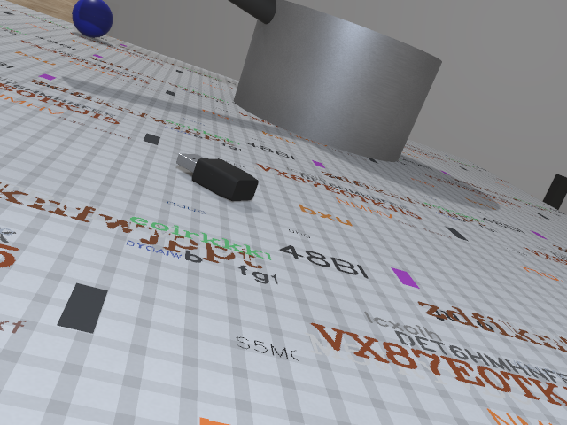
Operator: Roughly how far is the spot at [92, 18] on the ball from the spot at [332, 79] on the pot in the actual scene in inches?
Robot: A string stretched from the spot at [92, 18] on the ball to the spot at [332, 79] on the pot would measure 11.2 inches.
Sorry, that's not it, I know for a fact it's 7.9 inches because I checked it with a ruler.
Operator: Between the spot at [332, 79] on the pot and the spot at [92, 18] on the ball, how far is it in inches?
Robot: The spot at [92, 18] on the ball and the spot at [332, 79] on the pot are 7.9 inches apart.
